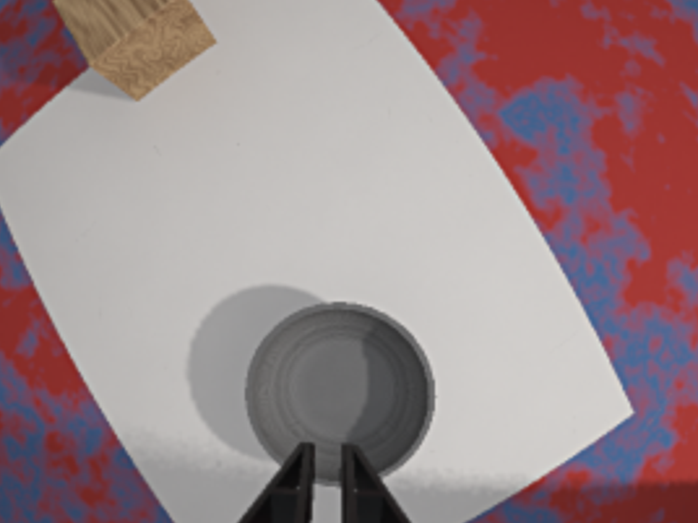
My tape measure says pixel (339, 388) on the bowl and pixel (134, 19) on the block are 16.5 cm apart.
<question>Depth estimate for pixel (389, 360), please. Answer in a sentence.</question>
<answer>Pixel (389, 360) sits 19.3 cm from the camera.</answer>
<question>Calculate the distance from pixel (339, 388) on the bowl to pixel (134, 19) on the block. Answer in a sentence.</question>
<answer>The Euclidean distance from pixel (339, 388) on the bowl to pixel (134, 19) on the block measures 16.5 cm.</answer>
